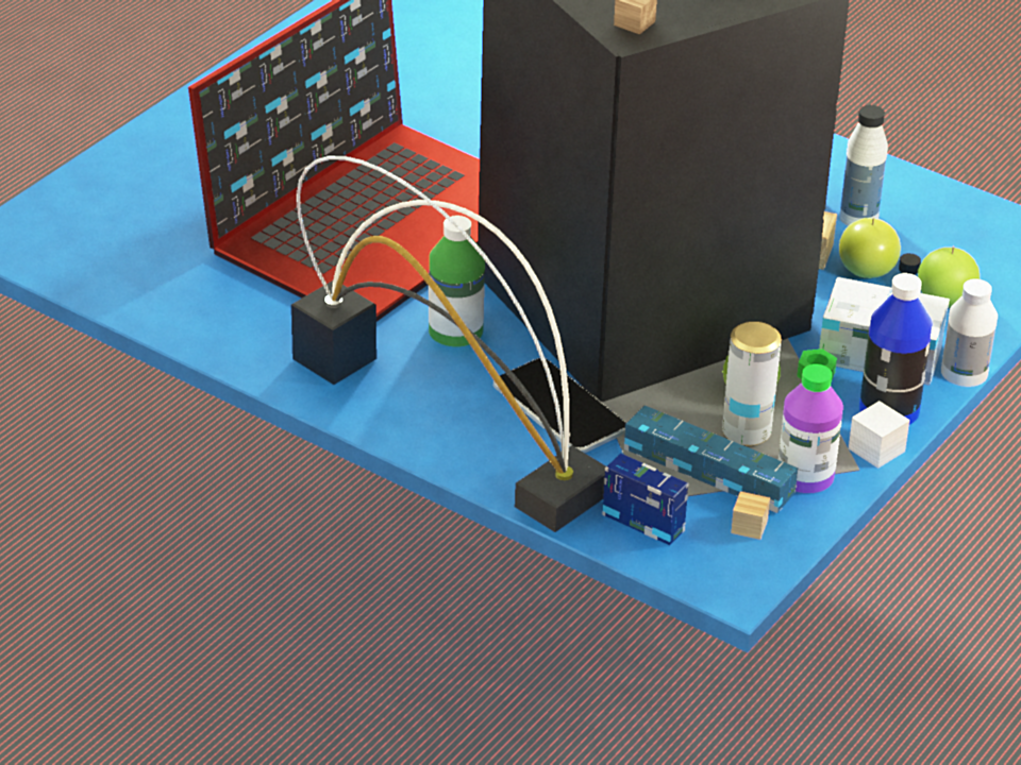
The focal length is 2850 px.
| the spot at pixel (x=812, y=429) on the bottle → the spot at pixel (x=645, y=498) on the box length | 0.19 meters |
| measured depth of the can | 3.02 meters |
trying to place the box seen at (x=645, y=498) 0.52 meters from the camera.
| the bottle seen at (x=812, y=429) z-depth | 2.96 meters |
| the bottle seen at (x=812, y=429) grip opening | 0.06 meters |
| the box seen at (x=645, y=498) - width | 0.09 meters |
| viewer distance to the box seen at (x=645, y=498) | 2.93 meters |
